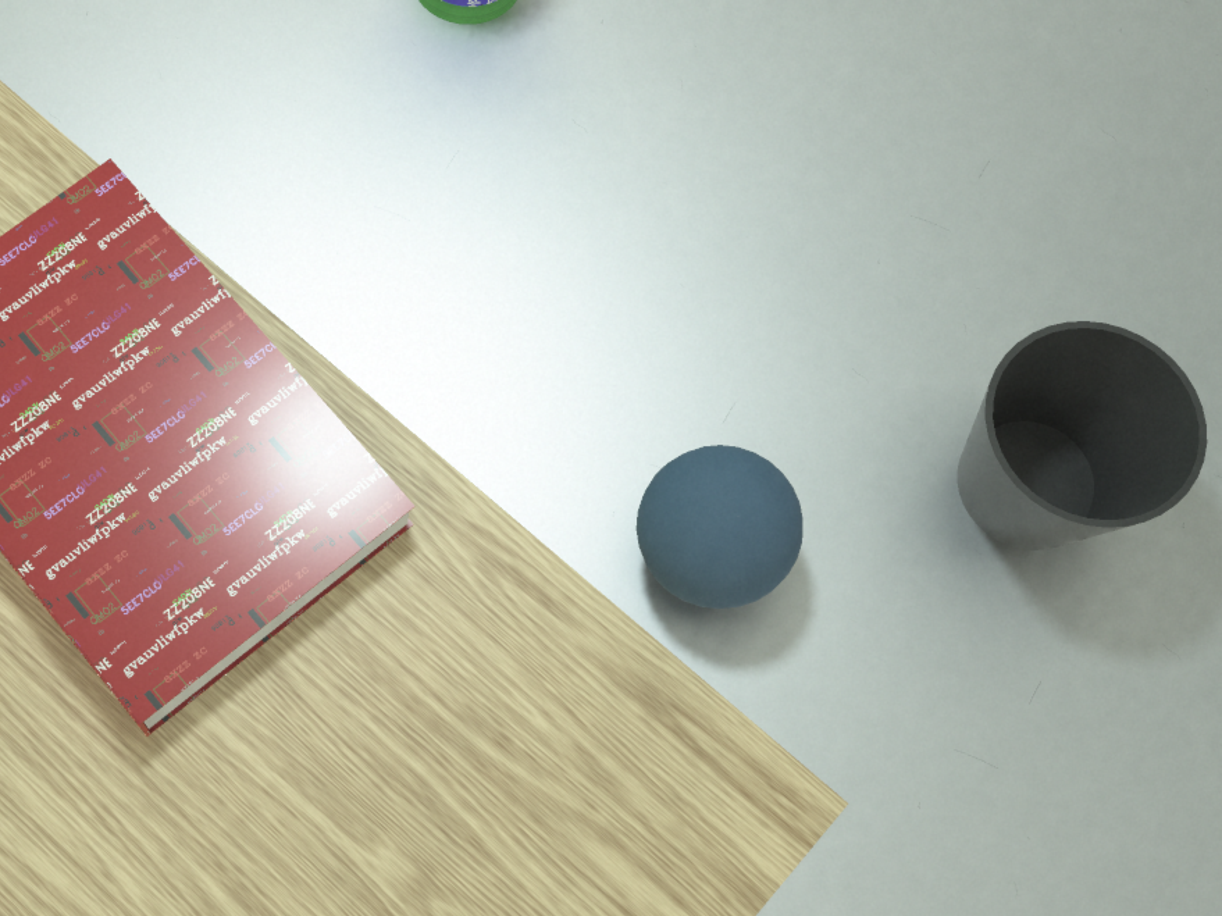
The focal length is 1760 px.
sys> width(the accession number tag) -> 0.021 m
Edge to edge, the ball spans 0.065 m.
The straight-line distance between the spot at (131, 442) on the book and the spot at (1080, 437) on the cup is 0.405 m.
